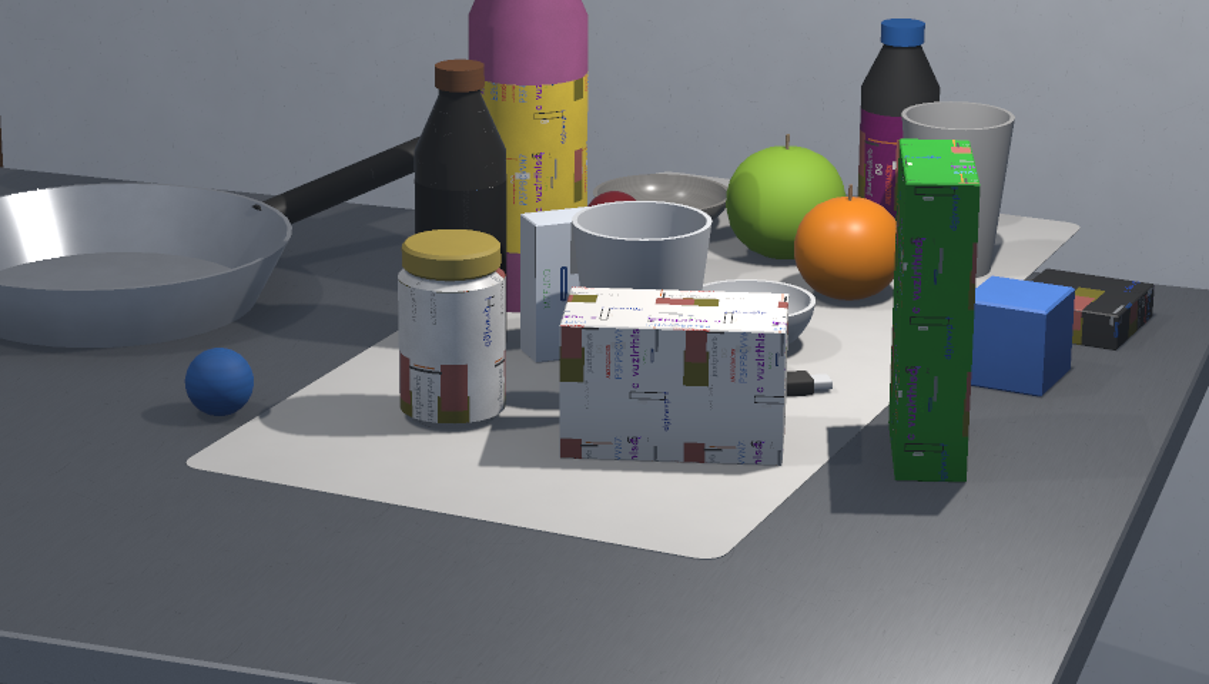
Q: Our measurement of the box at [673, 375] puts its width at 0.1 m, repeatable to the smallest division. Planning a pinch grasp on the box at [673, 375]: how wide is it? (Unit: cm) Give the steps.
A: Actual span = 10.0 cm (from the question)
So the width is 10.0 cm.
